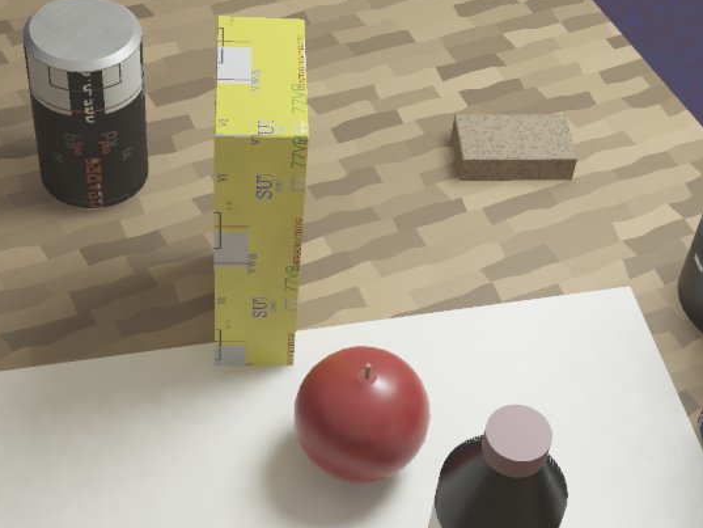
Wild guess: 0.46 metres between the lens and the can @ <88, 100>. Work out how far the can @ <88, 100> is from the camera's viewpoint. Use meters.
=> 0.808 metres from the camera.
